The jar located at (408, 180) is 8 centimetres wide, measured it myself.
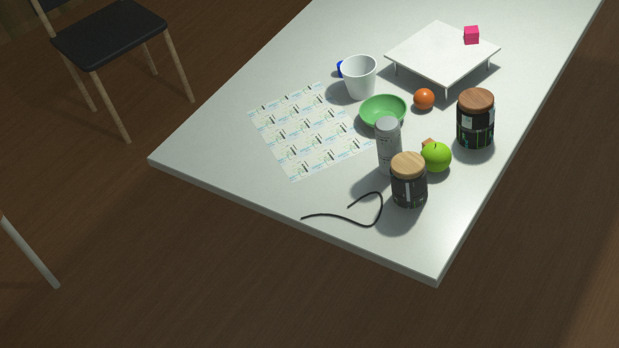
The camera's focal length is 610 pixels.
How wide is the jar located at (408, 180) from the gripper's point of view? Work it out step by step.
Actual size: about 8.0 cm (your figure)
There's nothing to calculate: the width is 8.0 cm.
